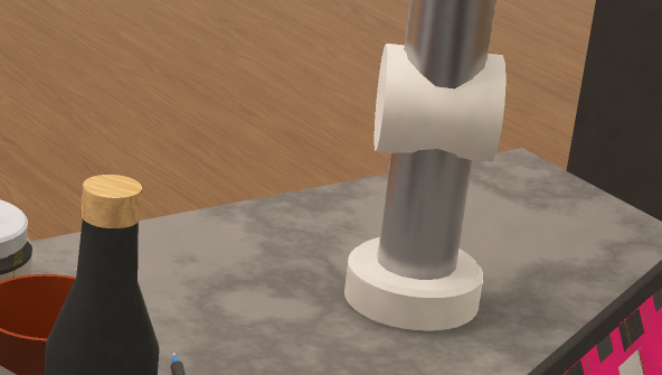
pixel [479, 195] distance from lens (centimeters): 153.6
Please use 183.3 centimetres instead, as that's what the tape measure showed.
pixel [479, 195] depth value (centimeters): 183.3
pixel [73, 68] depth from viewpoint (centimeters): 455.3
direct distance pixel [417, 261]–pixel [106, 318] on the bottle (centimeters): 50.3
